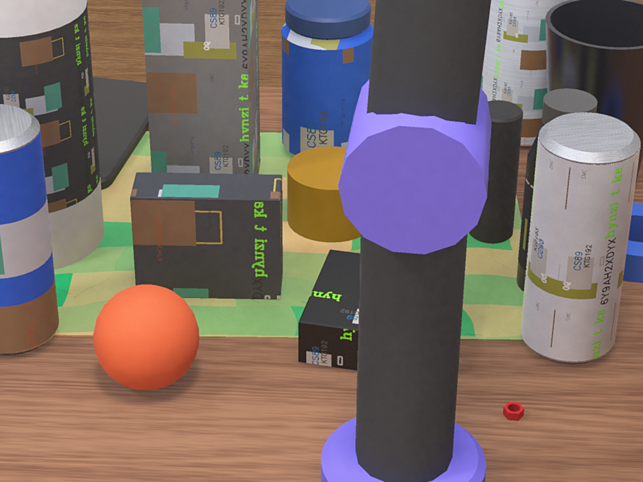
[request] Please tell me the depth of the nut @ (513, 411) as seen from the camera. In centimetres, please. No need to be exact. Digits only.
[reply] 84
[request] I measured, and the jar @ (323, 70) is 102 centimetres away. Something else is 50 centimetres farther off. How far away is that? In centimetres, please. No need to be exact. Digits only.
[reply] 152
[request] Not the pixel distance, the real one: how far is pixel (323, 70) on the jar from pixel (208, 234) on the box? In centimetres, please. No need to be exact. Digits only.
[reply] 17
